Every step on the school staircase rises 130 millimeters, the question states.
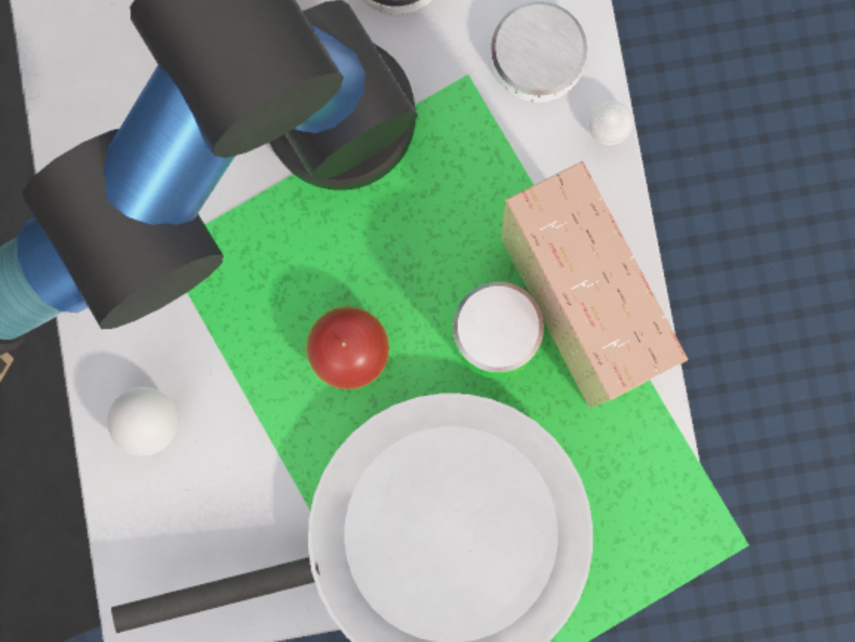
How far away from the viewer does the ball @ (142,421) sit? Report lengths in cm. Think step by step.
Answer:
Real span: about 5.8 cm
Edges: (118, 445), (167, 396)
Apparent span = sqrt((167 - 118)^2 + (445 - 396)^2) = 69 px
Focal length: about 1530 px
Distance = focal length * real span / apparent span = 1530 * 5.8 / 69 = 128.6 cm
